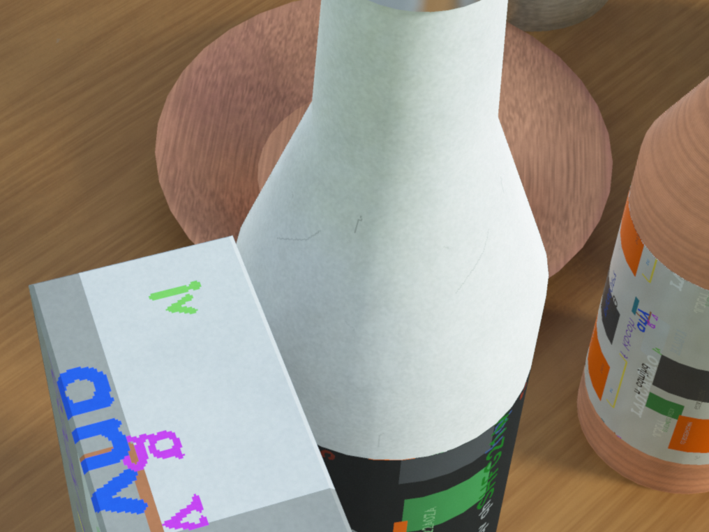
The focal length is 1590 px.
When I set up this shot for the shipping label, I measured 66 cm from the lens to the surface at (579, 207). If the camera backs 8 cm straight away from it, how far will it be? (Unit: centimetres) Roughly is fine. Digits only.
74
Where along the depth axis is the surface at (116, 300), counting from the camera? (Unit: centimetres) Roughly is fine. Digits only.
35
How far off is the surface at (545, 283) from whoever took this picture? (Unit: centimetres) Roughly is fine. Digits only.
41
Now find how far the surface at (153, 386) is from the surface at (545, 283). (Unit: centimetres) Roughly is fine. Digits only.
12
